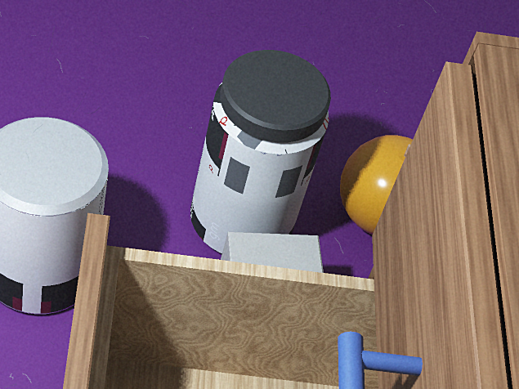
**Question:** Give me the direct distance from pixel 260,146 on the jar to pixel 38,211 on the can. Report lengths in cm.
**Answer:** 13.9

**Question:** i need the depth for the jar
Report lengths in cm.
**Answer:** 71.2

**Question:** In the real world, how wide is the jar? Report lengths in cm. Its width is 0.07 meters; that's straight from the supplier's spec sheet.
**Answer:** 7

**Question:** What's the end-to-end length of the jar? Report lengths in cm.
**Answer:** 11.9

